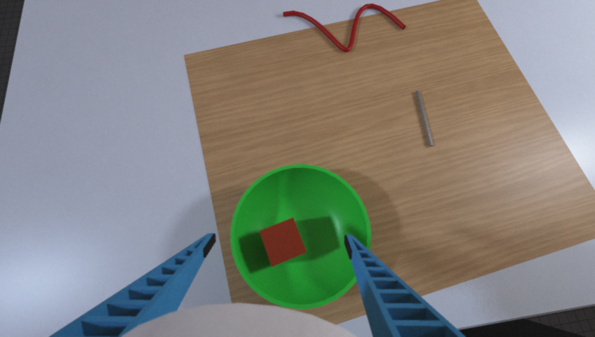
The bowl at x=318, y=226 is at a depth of 9.3 in.
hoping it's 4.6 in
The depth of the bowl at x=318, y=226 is 9.3 in.
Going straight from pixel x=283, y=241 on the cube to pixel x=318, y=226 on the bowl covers 1.8 in.
